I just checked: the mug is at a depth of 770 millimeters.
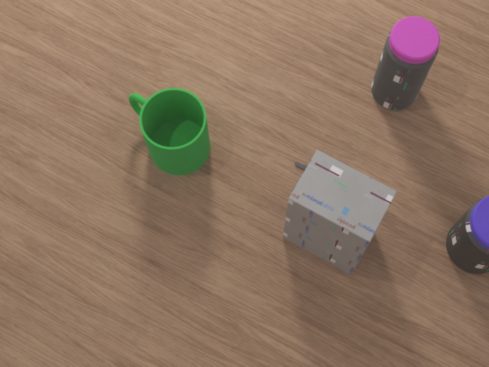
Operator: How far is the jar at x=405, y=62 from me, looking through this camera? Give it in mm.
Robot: 685 millimeters
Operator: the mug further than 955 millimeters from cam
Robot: no
